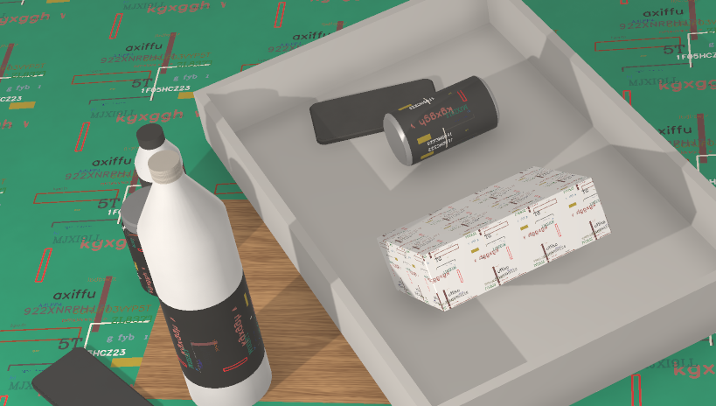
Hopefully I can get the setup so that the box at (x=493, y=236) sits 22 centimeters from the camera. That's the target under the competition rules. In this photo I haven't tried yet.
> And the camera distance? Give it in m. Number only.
1.78
